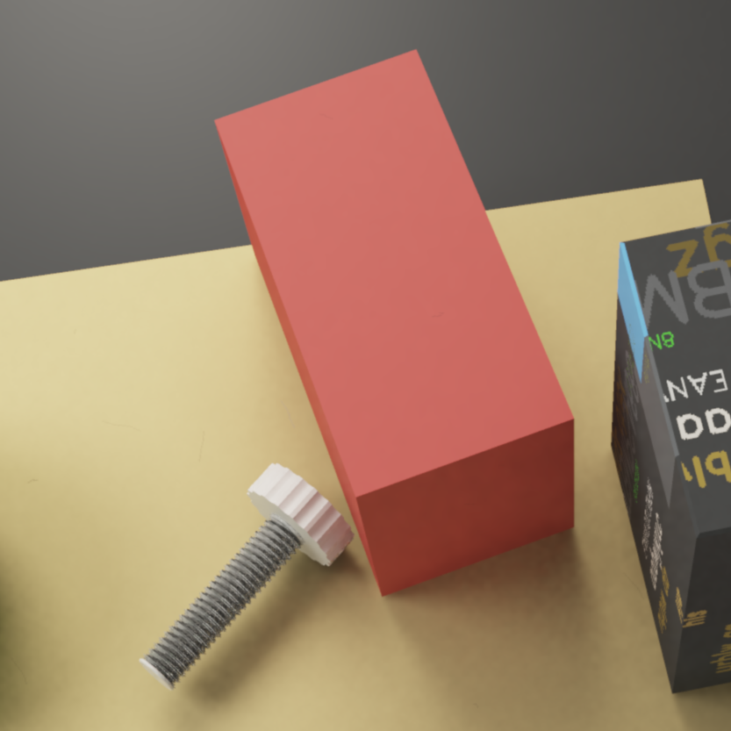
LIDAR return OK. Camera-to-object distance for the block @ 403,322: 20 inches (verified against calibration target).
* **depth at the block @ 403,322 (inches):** 20
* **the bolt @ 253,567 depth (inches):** 21
